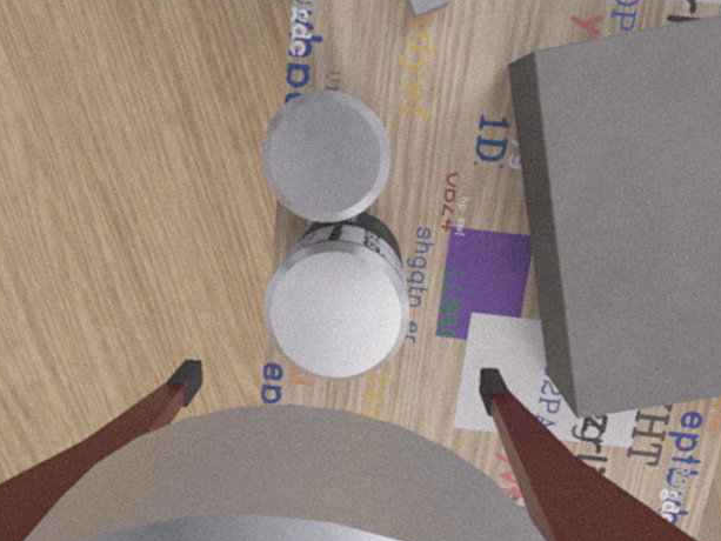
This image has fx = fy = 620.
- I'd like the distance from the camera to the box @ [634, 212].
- Roughly 32 cm
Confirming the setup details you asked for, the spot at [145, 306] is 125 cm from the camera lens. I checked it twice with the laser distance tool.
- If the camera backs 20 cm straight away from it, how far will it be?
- 145 cm
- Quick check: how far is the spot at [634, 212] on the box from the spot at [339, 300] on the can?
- Roughly 16 cm
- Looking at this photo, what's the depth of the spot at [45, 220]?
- Roughly 122 cm
